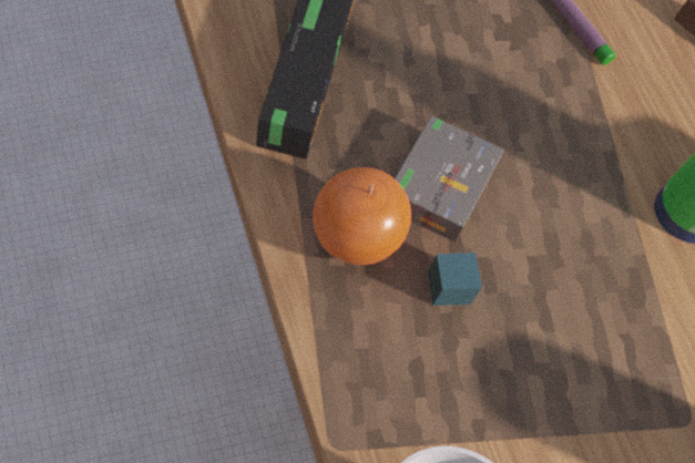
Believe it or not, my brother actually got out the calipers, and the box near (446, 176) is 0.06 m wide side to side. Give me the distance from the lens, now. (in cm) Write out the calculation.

Actual size = 6.0 cm, as given
Opposite edges: (407, 158), (479, 196)
Size in the image = √((479 - 407)² + (196 - 158)²) = 81 px
Focal length ≈ 860 px
Depth = focal length · actual size / size in the image = 860 · 6.0 / 81 = 63.7 cm
